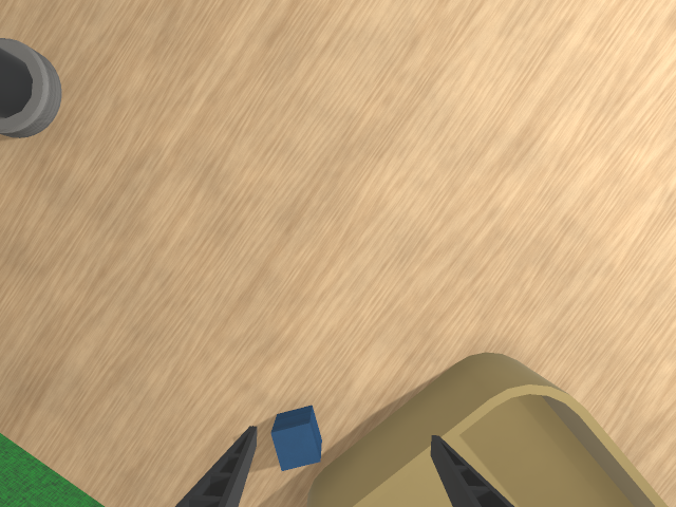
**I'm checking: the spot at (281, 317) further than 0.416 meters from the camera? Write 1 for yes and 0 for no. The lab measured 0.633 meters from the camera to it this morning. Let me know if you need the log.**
1

